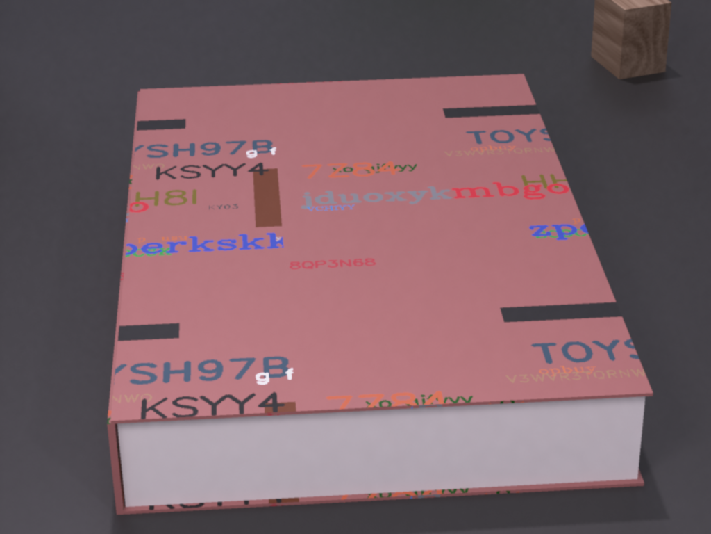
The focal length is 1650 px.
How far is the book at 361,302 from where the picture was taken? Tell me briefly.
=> 49.6 cm, roughly.
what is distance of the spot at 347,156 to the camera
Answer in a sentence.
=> I'd say 58 cm.
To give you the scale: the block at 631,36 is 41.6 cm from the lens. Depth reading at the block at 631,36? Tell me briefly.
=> 41.6 cm.
